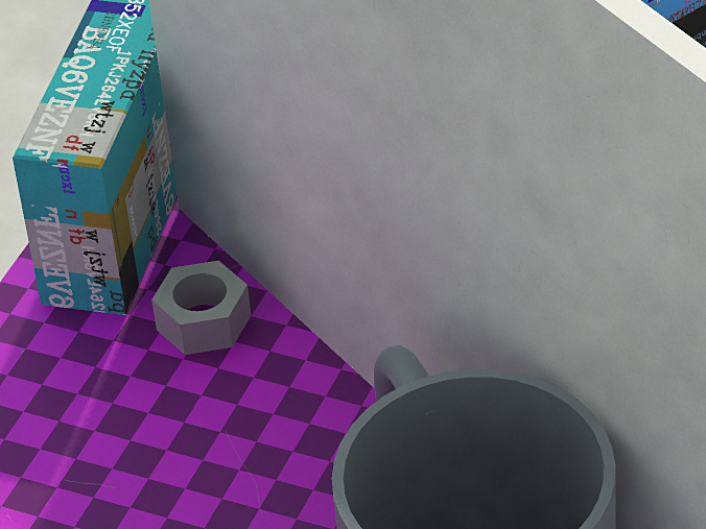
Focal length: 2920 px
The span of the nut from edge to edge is 1.1 inches.
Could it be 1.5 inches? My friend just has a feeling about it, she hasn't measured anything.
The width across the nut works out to 1.1 inches.
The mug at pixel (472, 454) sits 32.1 inches from the camera.
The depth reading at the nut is 36.2 inches.
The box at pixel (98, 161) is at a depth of 34.5 inches.
